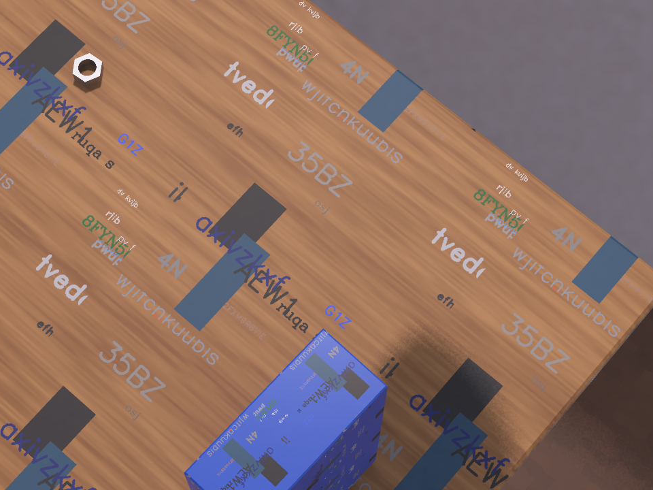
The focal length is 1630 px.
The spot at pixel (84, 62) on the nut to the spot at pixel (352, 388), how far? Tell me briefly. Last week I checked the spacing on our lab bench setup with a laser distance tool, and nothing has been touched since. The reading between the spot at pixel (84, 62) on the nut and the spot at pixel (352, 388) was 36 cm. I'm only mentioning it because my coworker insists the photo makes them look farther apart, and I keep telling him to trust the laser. 36 cm
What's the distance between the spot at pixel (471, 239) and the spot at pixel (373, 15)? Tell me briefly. Straight line: 95 cm.
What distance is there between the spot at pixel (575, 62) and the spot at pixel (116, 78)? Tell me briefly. 72 cm
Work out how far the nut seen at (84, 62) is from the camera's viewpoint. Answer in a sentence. The camera is 106 cm from the nut seen at (84, 62).
